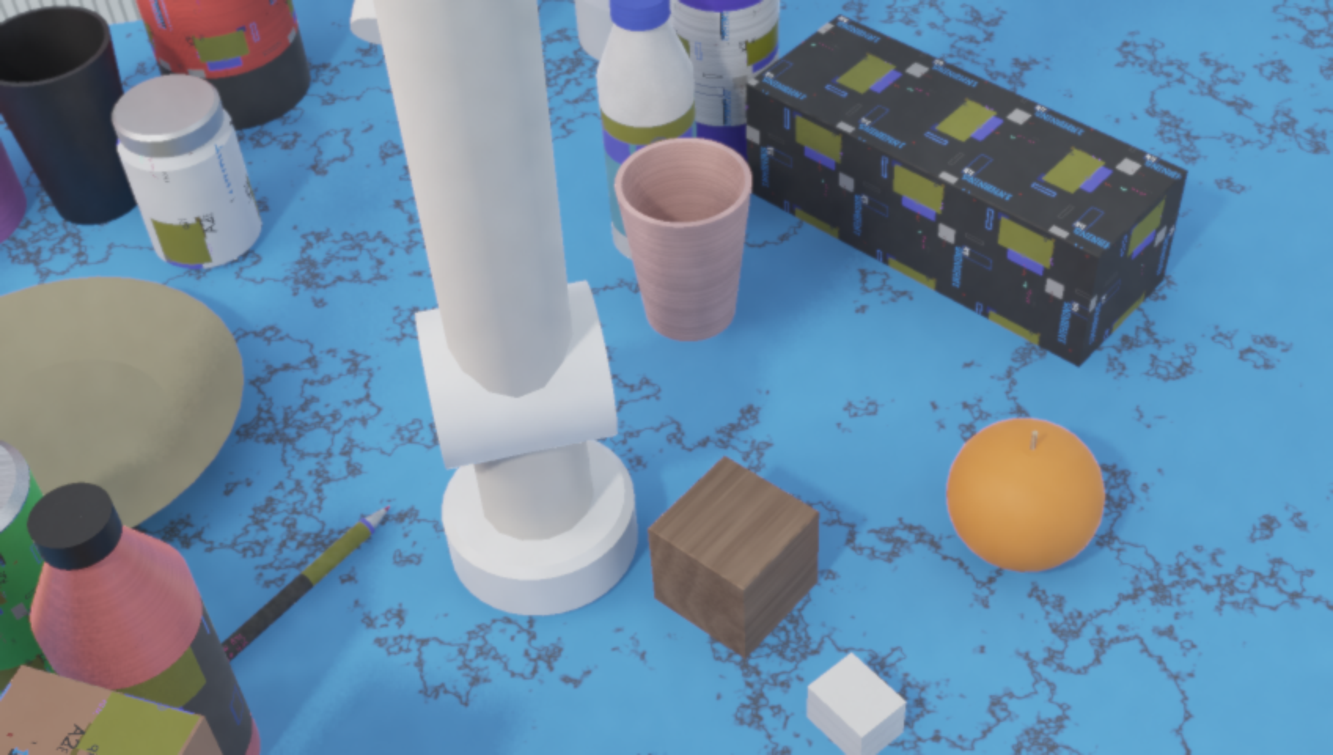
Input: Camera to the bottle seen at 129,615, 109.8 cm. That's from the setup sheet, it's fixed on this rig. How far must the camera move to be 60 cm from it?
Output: 49.8 cm
